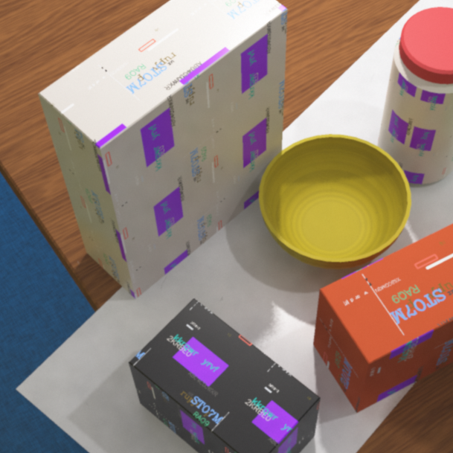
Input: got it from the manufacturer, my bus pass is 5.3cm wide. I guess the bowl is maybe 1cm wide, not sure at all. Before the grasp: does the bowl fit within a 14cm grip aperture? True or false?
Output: True.
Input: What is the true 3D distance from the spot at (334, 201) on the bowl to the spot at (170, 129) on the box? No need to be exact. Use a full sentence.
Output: The Euclidean distance from the spot at (334, 201) on the bowl to the spot at (170, 129) on the box measures 21cm.
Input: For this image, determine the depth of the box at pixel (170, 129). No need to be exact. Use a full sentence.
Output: The depth of the box at pixel (170, 129) is 66cm.
